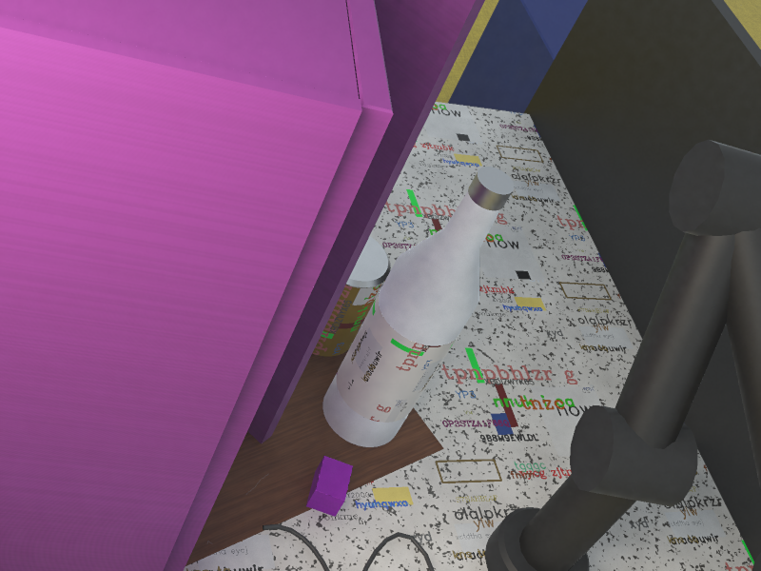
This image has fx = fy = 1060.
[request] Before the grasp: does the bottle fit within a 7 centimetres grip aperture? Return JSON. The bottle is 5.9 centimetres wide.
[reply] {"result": true}
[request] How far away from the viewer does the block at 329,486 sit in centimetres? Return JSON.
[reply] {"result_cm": 70.5}
